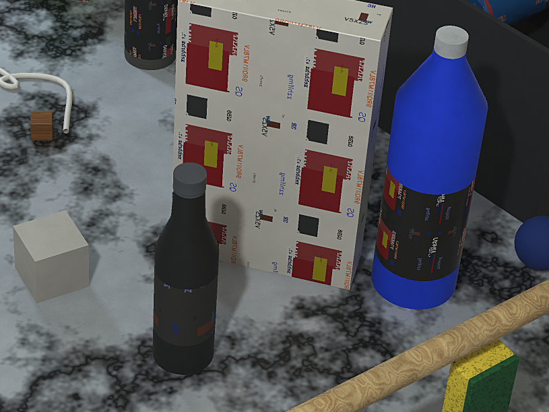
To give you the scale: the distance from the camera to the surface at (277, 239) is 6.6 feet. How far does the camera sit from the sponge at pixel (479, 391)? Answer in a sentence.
Measured from the camera, the sponge at pixel (479, 391) is 5.6 feet away.
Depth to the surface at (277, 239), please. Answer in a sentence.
The range from the camera to the surface at (277, 239) is 6.6 feet.
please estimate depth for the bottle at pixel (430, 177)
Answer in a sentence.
The distance from the camera to the bottle at pixel (430, 177) is 6.2 feet.
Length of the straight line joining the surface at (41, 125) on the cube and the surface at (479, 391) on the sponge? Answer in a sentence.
A string stretched from the surface at (41, 125) on the cube to the surface at (479, 391) on the sponge would measure 2.5 feet.
